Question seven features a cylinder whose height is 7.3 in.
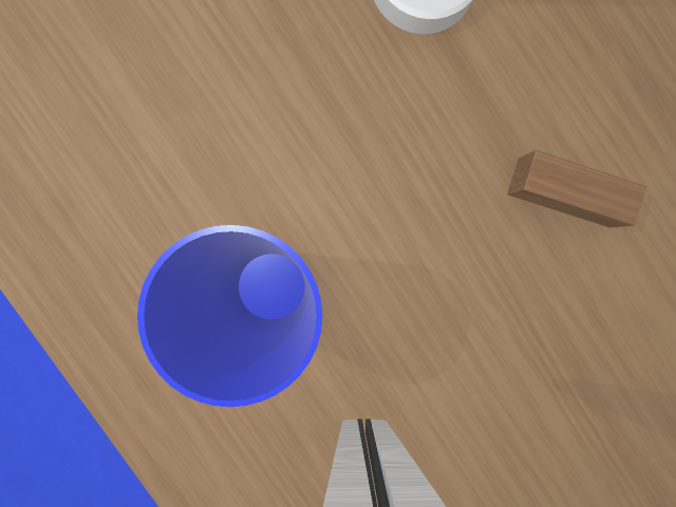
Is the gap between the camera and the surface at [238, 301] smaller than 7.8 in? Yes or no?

No.

